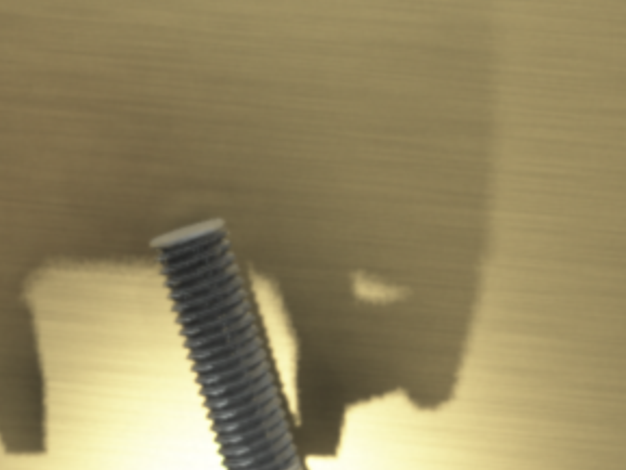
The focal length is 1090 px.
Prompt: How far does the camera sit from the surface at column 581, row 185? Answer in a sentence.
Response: The camera sees the surface at column 581, row 185 at a depth of 0.18 m.

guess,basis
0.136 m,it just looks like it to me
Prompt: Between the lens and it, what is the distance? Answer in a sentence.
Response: The camera is separated from the surface at column 581, row 185 by 0.18 m.

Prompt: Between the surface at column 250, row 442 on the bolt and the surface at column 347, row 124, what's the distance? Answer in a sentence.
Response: Measured in 3D, the distance from the surface at column 250, row 442 on the bolt to the surface at column 347, row 124 is 0.052 m.

